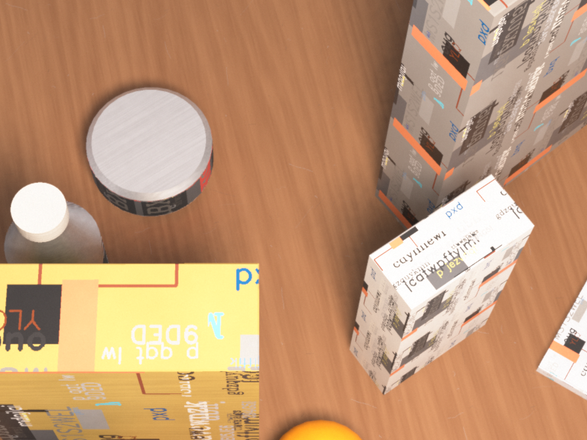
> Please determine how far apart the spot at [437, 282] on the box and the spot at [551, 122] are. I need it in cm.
The distance is about 20.7 cm.
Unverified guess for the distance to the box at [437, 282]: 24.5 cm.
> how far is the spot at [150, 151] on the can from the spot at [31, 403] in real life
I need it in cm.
About 22.9 cm.
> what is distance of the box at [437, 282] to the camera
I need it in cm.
Around 72.1 cm.
